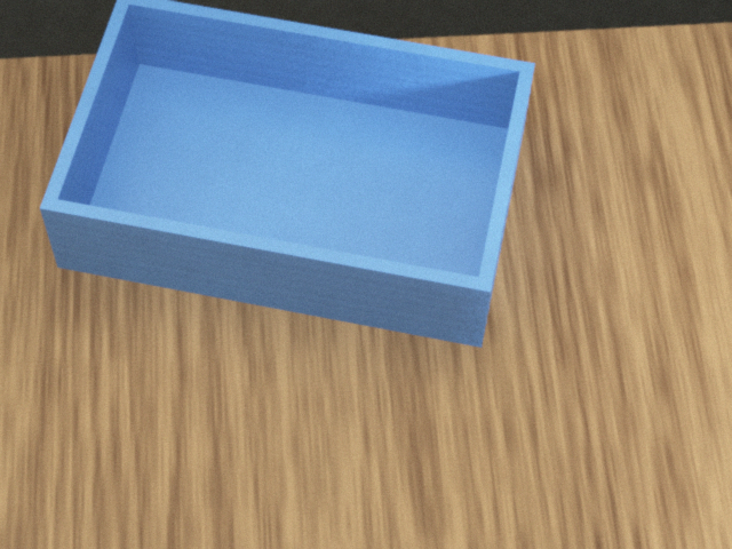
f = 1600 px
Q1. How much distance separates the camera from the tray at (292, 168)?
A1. about 46.3 centimeters

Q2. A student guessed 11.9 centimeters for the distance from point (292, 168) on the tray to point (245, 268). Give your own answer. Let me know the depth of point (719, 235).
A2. about 45.6 centimeters

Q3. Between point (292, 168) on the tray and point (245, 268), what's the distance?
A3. about 4.8 centimeters

